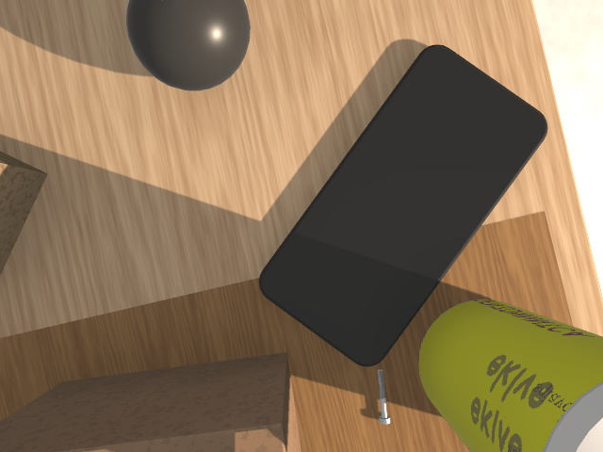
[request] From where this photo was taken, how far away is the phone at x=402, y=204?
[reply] About 22.9 cm
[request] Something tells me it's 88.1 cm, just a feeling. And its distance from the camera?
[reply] About 22.9 cm
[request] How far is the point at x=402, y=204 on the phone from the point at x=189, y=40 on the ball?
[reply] About 12.6 cm
